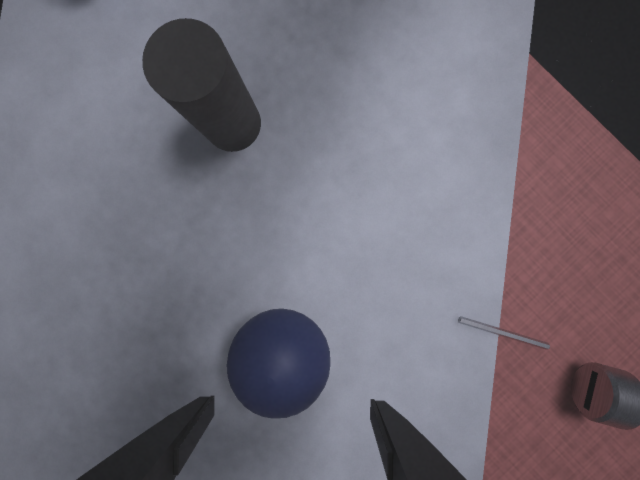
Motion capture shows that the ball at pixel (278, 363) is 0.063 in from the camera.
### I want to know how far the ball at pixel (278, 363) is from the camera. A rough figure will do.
That 0.063 in doesn't fit this picture. I'd estimate 7 in.

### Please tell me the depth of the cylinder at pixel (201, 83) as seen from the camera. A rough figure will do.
Maybe 7 in.

